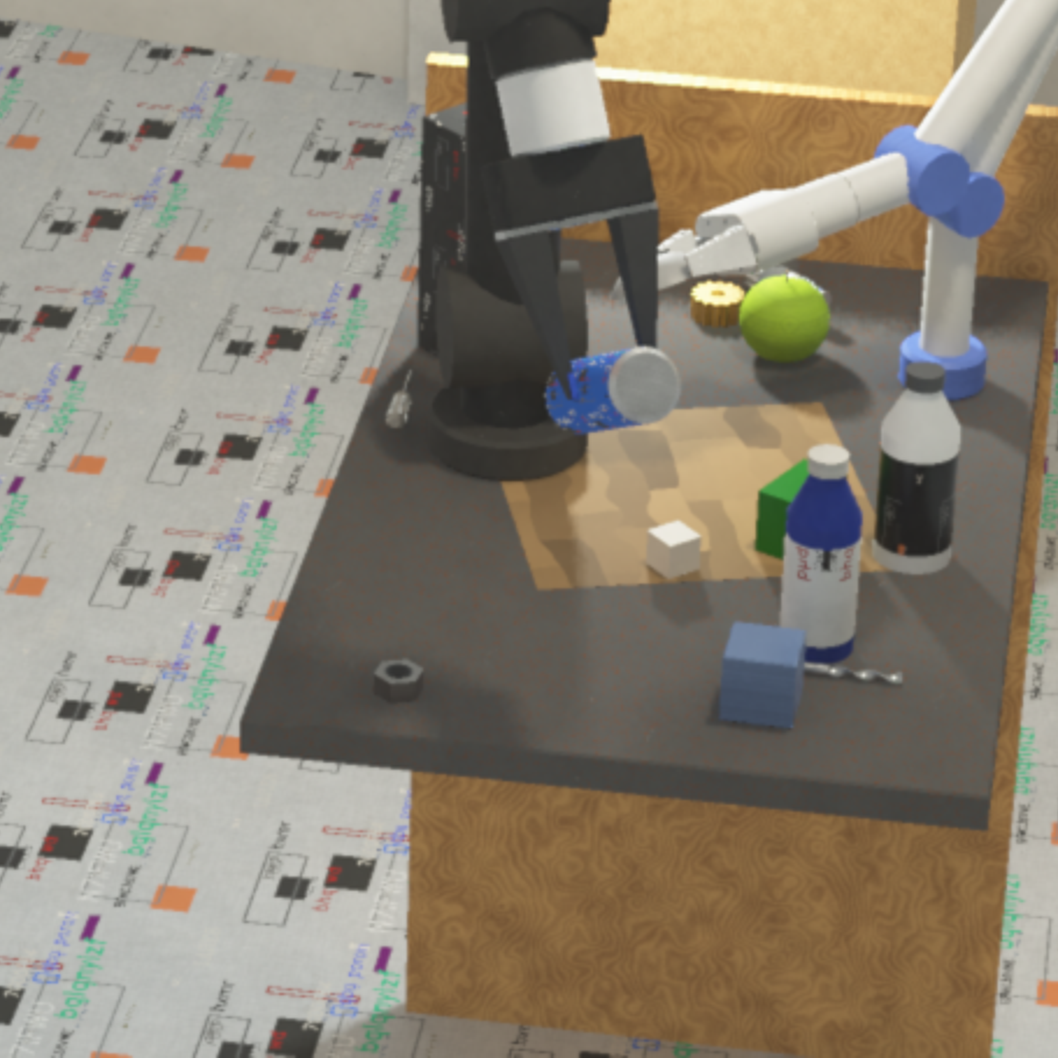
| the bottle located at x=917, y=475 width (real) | 6 cm |
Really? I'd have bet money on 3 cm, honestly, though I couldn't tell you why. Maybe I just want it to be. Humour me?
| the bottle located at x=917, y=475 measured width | 6 cm |
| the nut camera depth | 345 cm |
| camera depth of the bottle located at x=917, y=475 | 361 cm |
